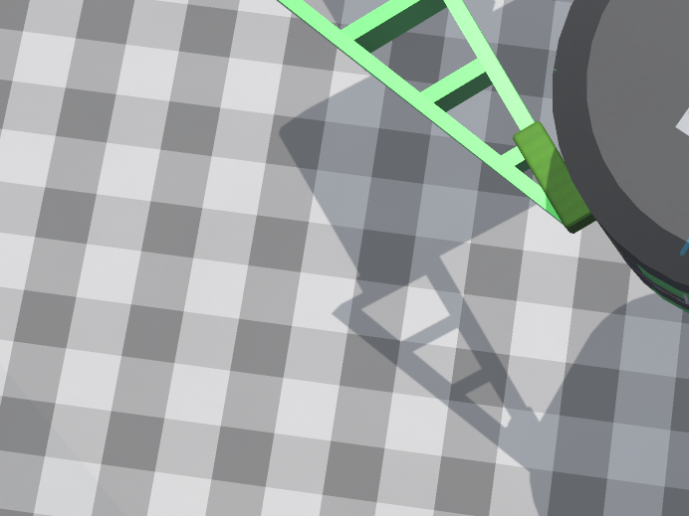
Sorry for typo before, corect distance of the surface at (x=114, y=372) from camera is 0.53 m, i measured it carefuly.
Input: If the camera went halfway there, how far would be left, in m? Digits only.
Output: 0.265
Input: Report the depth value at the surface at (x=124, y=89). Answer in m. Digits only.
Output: 0.552
